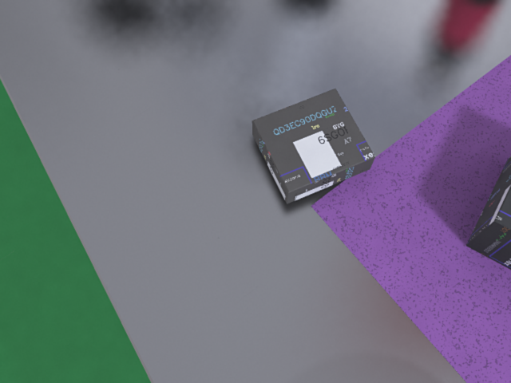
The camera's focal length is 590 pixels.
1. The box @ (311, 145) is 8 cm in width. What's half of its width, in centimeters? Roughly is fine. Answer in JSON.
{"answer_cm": 4}
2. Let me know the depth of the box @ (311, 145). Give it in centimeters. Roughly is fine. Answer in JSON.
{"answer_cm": 48}
